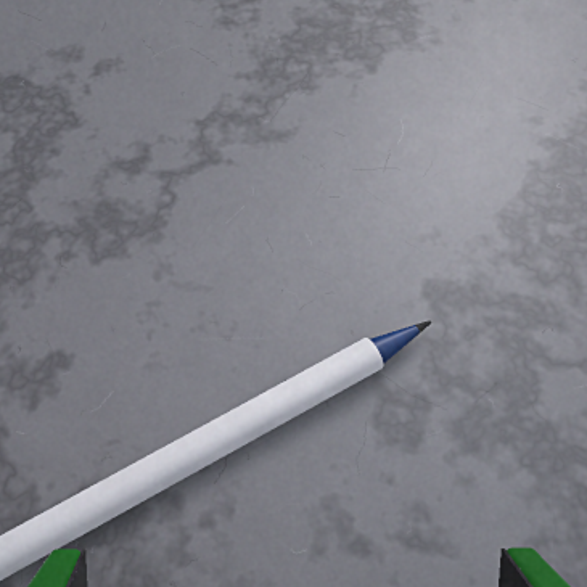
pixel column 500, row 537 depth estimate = 6.7in.
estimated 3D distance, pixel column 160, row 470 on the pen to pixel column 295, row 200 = 3.7in.
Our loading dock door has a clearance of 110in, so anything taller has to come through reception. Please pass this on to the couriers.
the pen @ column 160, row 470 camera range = 6.6in.
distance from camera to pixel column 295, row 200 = 8.6in.
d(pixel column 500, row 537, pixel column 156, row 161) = 5.8in.
